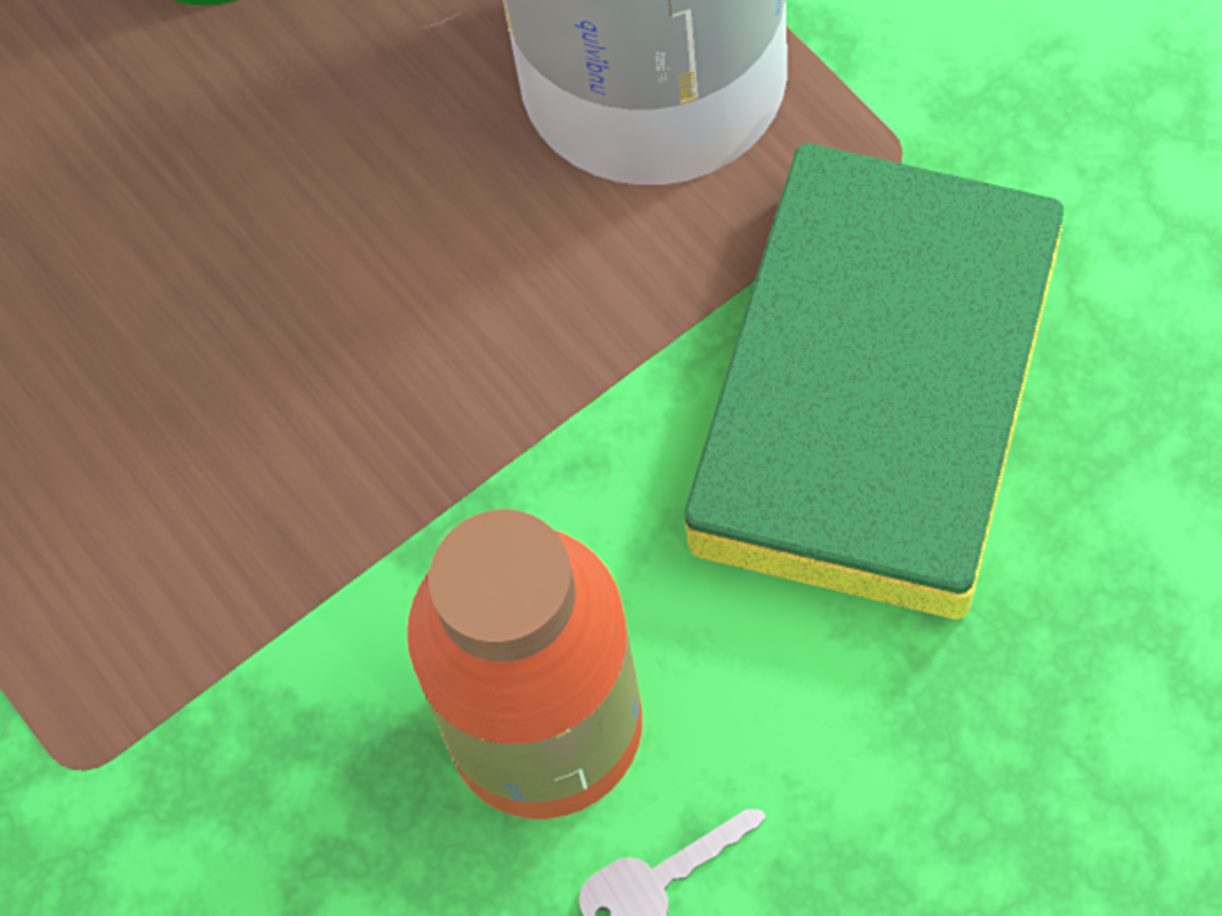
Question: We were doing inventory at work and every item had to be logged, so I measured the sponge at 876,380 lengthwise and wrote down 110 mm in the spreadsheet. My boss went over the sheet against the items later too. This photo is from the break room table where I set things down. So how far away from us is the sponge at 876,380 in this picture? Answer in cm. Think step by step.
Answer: Actual size ≈ 11.0 cm (given)
Edge pixels: (820, 587), (922, 170)
Size in the image = √((922 − 820)² + (587 − 170)²) = 429 px
Focal length ≈ 2520 px
Distance = focal length × actual size / size in the image = 2520 × 11.0 / 429 = 64.6 cm
